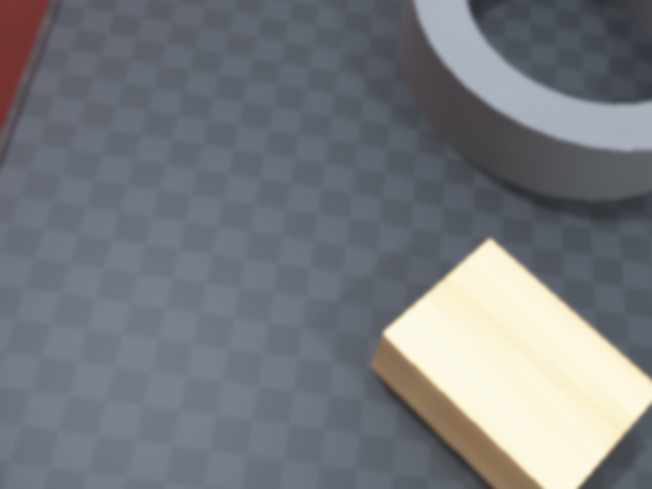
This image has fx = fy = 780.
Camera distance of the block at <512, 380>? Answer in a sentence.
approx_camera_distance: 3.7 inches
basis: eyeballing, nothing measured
That's 7 inches.
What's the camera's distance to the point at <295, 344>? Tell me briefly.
7.8 inches from the camera.
